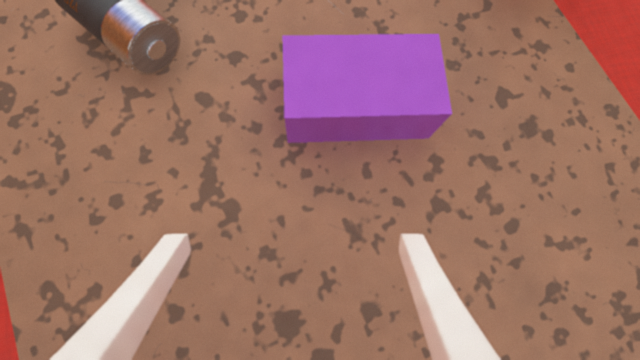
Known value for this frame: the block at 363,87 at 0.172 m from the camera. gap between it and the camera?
0.172 m.

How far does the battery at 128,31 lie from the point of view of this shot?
~0.174 m.

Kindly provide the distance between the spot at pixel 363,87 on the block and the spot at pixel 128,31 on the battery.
~0.125 m.

